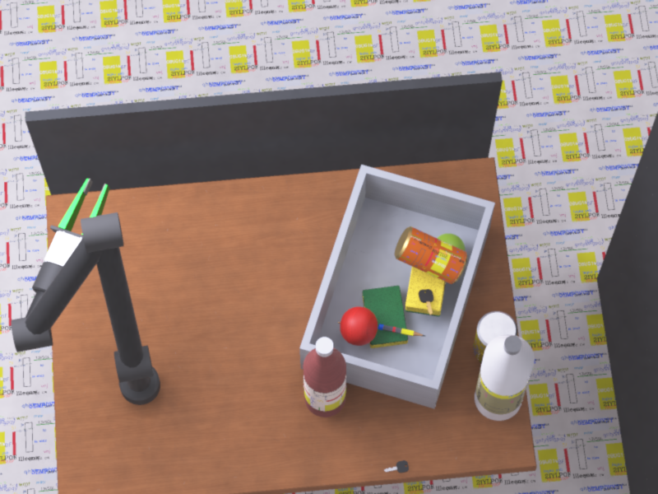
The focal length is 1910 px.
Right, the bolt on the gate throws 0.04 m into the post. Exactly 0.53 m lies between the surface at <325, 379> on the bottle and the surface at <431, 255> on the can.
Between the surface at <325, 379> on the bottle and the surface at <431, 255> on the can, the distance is 0.53 m.
